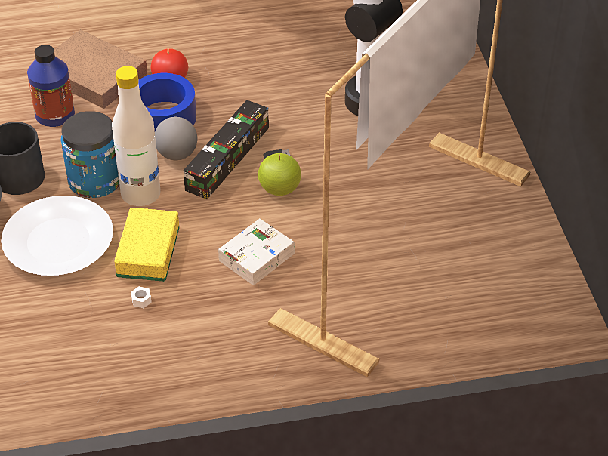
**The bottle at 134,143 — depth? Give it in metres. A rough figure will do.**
1.9 m

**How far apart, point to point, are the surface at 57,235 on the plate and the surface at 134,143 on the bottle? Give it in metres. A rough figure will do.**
0.2 m

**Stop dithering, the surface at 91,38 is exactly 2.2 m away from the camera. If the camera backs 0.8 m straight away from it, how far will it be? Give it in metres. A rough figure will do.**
3 m

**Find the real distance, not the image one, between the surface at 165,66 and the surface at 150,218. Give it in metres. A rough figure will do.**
0.3 m

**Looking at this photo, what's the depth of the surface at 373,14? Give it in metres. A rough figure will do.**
2 m

